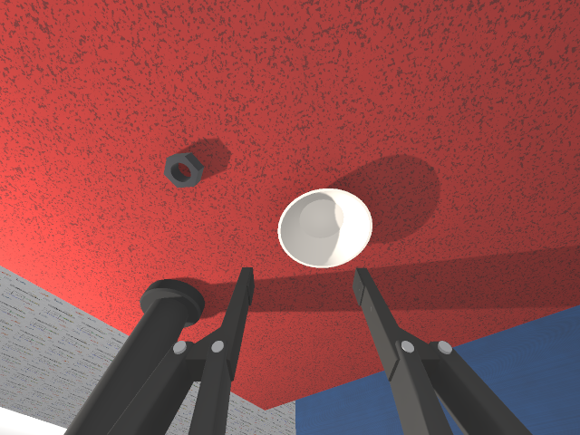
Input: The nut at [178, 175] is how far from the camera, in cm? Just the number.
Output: 23.3
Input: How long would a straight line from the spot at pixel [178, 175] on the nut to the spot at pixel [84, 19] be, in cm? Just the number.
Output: 13.9
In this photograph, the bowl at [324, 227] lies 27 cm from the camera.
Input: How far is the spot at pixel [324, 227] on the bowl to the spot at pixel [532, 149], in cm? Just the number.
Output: 22.9
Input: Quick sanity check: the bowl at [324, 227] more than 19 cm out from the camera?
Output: yes
